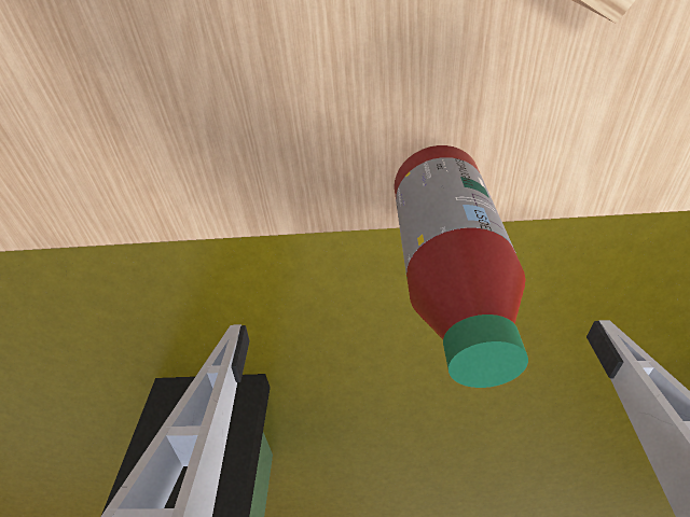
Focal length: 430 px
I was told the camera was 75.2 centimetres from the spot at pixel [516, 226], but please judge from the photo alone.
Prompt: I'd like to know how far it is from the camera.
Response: 138.3 centimetres

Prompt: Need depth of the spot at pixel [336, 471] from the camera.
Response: 258.1 centimetres

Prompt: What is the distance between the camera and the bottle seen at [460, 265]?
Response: 17.8 centimetres

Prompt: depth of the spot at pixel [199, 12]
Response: 20.7 centimetres

